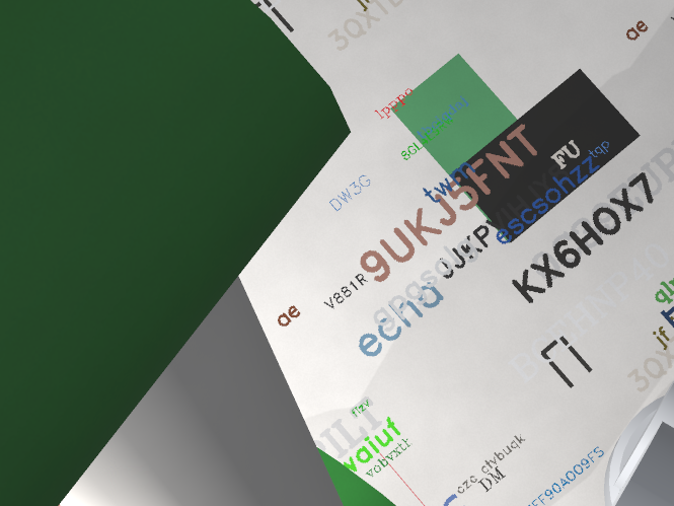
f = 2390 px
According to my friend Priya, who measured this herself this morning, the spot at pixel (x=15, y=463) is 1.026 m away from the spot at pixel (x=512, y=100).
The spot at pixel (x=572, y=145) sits 1.57 m from the camera.
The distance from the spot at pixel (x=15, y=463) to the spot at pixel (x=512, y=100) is 1.026 m.
